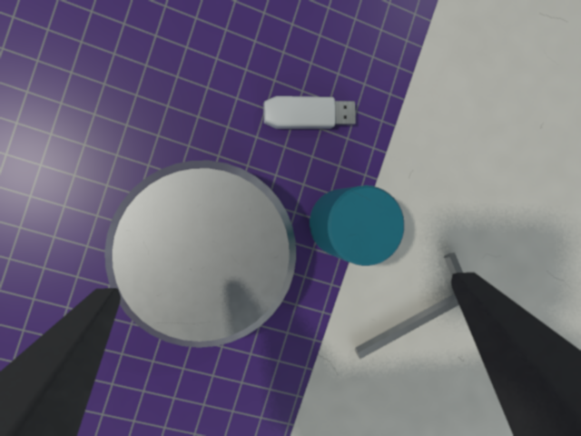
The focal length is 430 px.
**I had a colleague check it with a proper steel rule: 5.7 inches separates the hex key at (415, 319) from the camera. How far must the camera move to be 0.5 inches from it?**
5.2 inches

